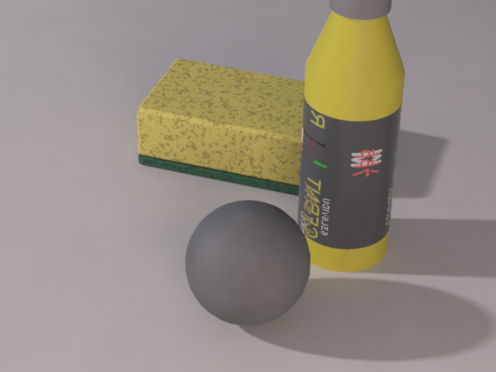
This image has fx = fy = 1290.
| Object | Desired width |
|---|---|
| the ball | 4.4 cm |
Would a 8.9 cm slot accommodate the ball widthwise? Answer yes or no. Yes.
